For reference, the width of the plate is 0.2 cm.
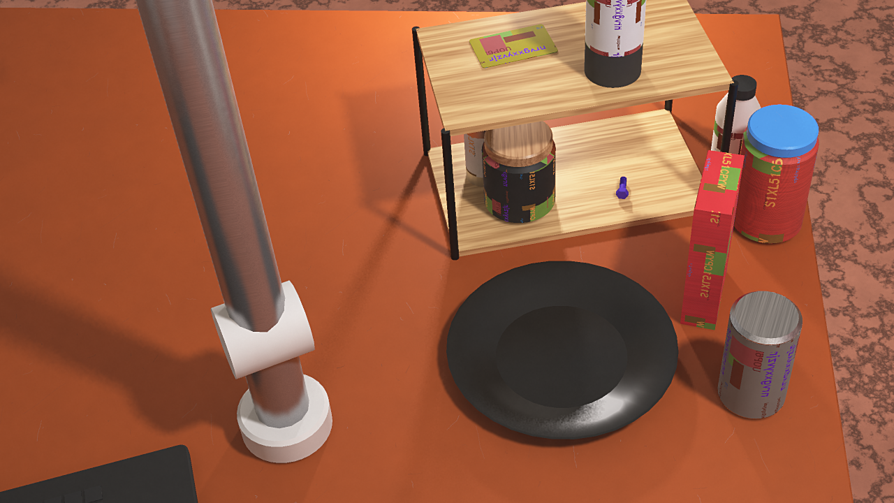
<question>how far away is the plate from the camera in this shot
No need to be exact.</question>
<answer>1.3 metres.</answer>
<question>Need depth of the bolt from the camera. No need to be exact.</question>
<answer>1.4 metres.</answer>
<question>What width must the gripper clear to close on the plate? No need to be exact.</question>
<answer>0.2 cm can't be right. It looks like about 0.2 metres.</answer>
